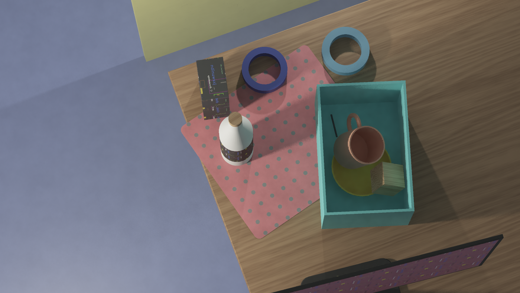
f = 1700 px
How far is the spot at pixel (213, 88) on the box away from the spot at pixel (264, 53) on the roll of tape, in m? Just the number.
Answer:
0.2
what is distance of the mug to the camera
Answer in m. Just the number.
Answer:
3.9
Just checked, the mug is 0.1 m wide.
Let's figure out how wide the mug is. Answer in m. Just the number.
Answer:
0.1
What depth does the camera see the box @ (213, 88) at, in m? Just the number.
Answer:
3.6
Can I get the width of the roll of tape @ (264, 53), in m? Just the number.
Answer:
0.1
